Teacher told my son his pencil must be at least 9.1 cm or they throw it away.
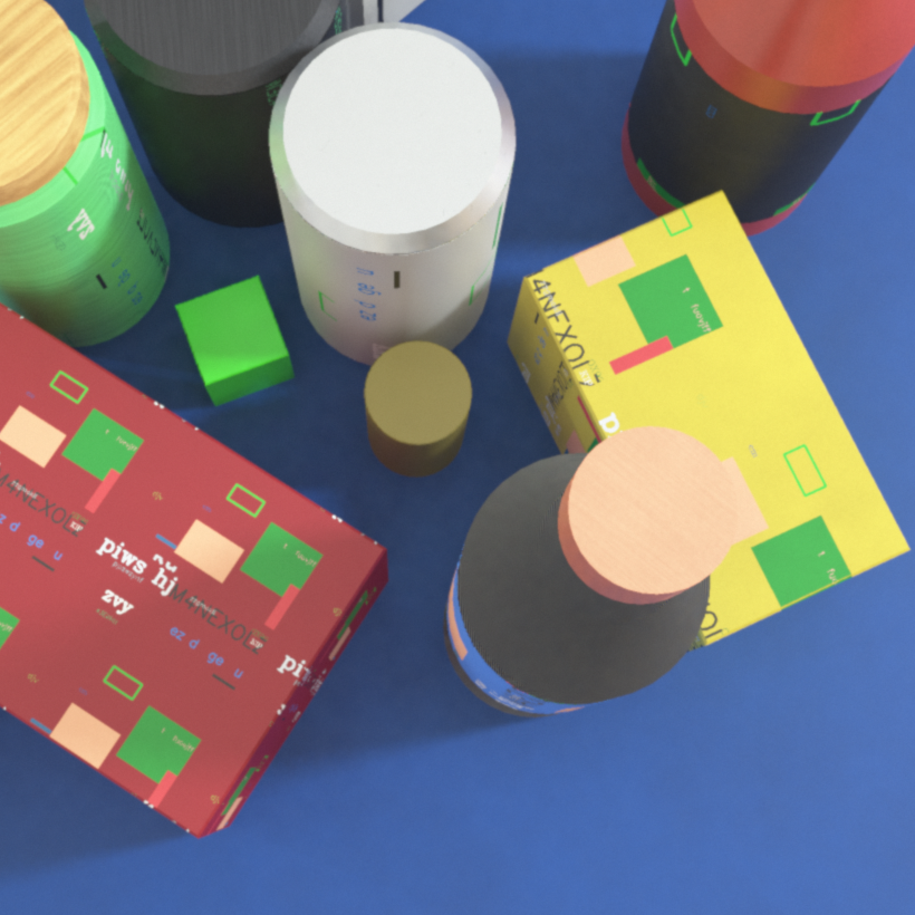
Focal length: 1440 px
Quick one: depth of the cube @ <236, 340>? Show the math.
Real size ≈ 2.9 cm
Endpoints: (194, 356), (276, 326)
Size in the image = √((276 - 194)² + (356 - 326)²) = 87 px
Distance = focal length · real size / size in the image = 1440 · 2.9 / 87 = 48.0 cm
